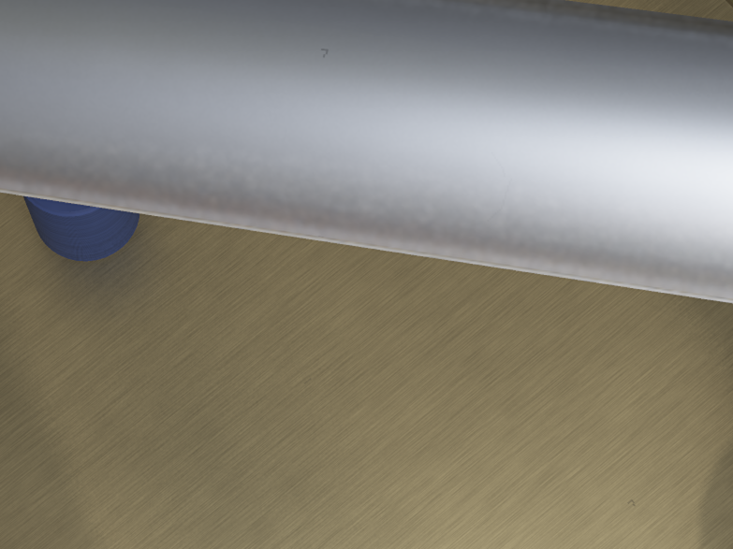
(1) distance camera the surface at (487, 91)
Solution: roughly 51.3 cm
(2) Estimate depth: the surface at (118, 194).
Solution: roughly 54.6 cm
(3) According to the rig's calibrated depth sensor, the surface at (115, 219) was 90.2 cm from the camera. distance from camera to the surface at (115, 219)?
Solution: 90.2 cm
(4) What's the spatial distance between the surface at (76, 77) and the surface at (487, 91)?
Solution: roughly 8.5 cm
